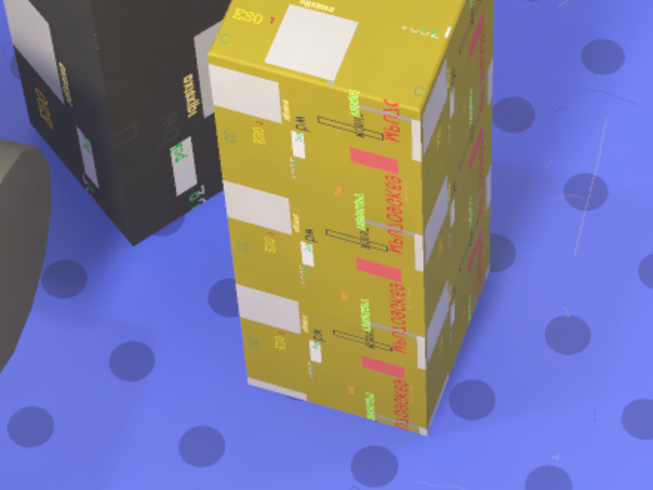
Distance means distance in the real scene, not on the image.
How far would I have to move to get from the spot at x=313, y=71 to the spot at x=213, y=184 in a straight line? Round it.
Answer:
23 cm
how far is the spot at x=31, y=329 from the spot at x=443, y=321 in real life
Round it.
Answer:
16 cm
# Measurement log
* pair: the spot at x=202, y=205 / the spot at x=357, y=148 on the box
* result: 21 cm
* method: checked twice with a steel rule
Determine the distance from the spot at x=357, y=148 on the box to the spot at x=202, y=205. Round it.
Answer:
21 cm
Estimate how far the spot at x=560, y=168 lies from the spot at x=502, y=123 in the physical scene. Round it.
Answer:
3 cm
